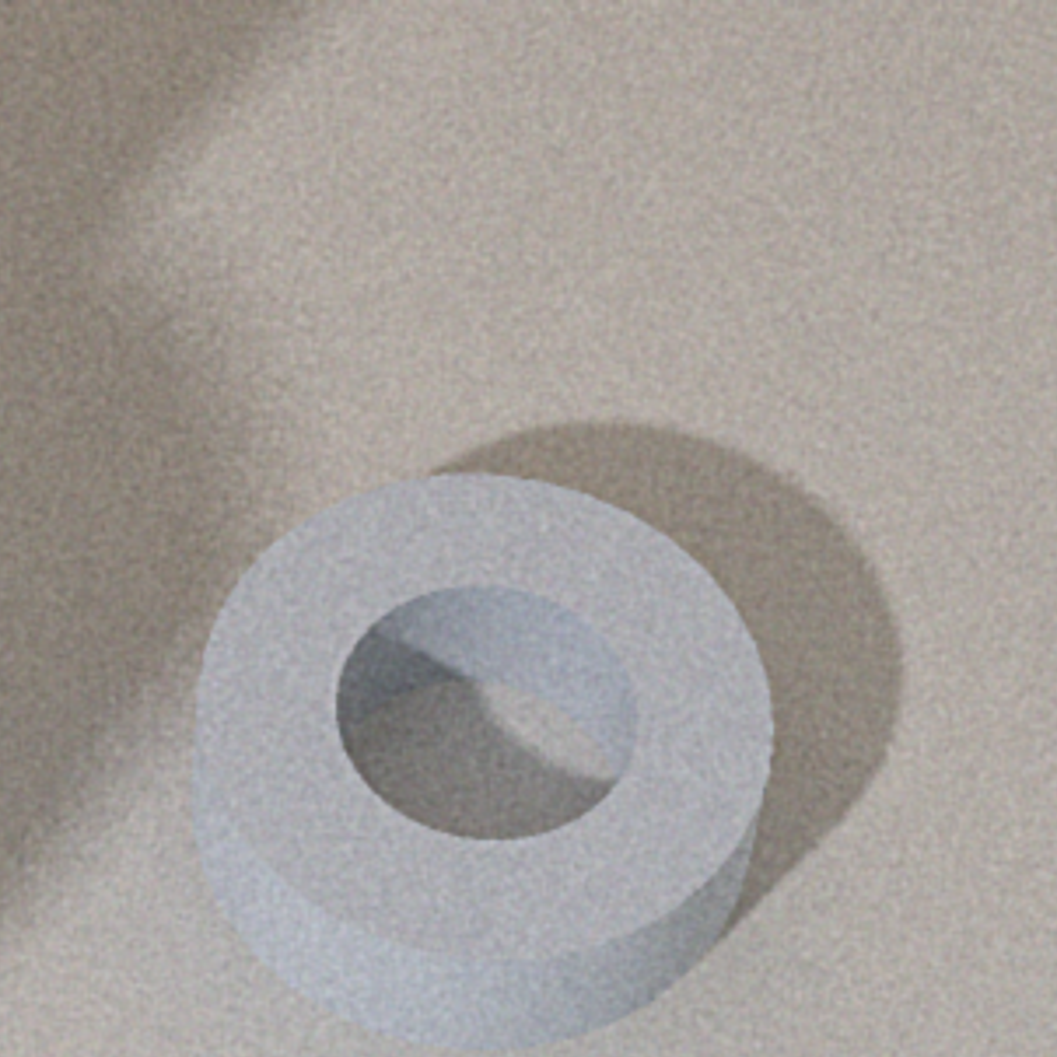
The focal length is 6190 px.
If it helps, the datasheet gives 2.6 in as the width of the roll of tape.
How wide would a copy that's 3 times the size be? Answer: 7.8 in
